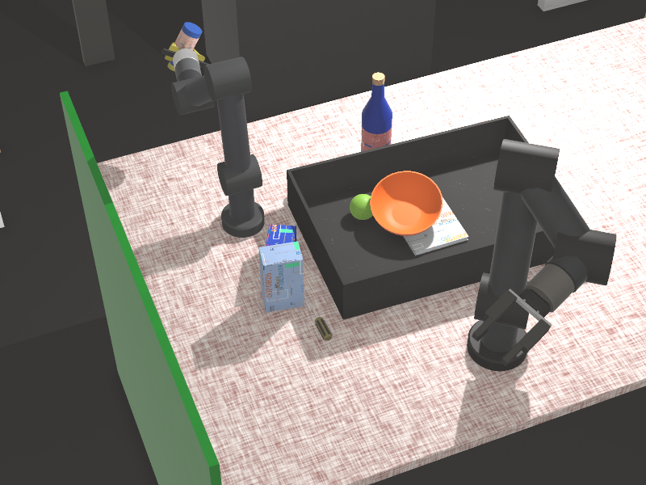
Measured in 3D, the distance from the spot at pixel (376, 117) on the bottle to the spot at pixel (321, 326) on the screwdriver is 56cm.
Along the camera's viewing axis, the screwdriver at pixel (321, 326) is 272cm out.
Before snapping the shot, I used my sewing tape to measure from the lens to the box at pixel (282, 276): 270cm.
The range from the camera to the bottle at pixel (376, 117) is 295cm.
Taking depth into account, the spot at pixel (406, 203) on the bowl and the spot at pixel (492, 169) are 28cm apart.
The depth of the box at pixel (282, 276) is 270cm.
